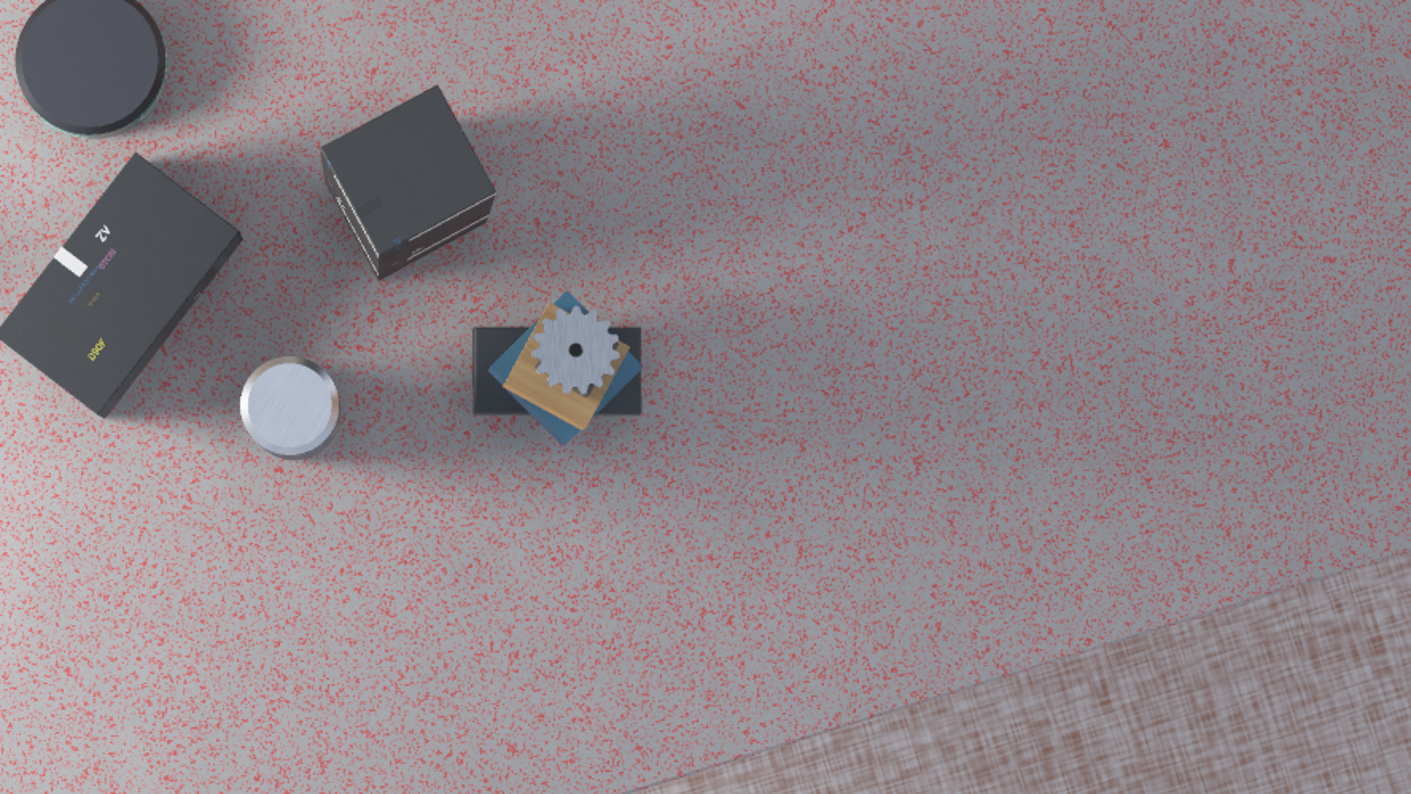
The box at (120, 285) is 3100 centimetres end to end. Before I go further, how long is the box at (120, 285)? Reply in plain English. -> That 3100 centimetres doesn't fit this picture. I'd estimate 13 centimetres.
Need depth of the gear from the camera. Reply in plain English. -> 223 centimetres or so.
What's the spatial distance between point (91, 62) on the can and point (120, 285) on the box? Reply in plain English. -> About 13 centimetres.
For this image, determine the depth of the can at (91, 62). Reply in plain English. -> Looks like 239 centimetres.
